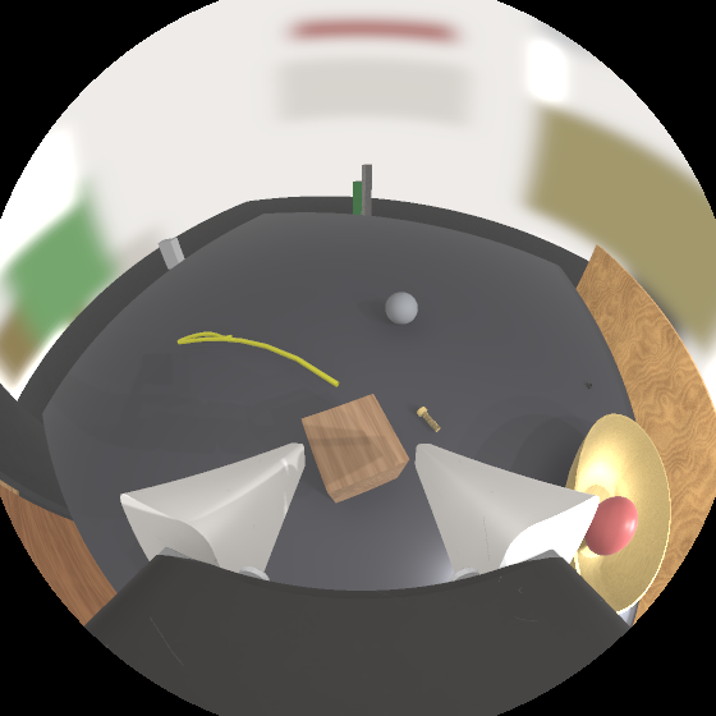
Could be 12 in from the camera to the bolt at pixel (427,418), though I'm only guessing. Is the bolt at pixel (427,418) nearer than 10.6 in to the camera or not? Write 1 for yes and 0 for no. 1
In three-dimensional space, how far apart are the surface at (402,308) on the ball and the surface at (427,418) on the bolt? 5 in
